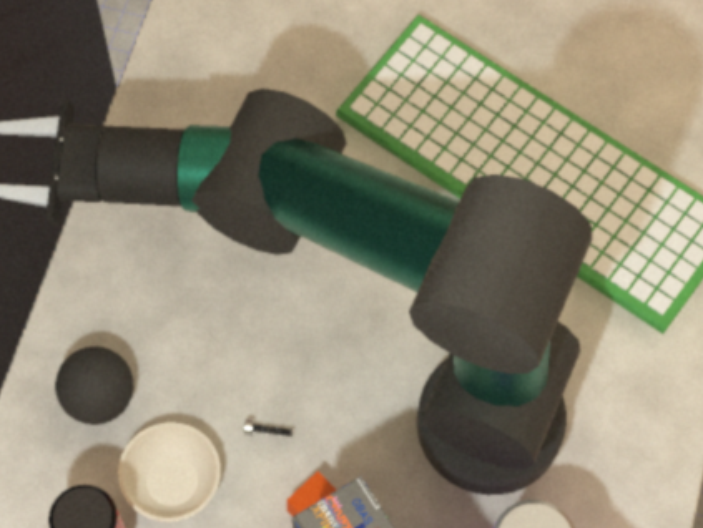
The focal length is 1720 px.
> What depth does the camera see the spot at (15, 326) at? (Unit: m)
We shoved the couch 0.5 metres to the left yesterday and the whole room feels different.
about 2.344 metres
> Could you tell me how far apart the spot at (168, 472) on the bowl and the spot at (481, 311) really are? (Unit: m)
about 0.429 metres
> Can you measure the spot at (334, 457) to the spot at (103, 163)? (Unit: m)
about 0.317 metres
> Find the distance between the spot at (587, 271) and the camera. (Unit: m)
about 1.522 metres
